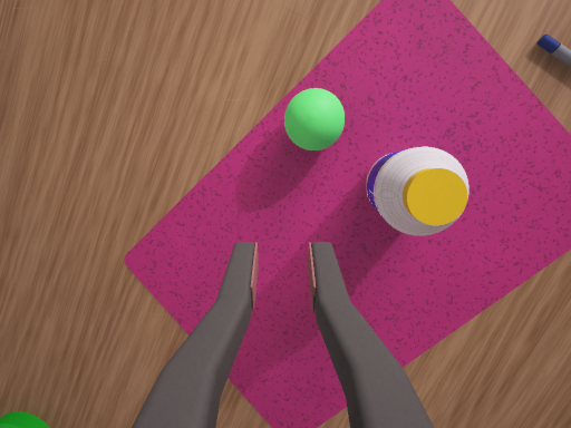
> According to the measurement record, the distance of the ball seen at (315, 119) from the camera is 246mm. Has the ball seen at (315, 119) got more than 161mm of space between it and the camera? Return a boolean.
true
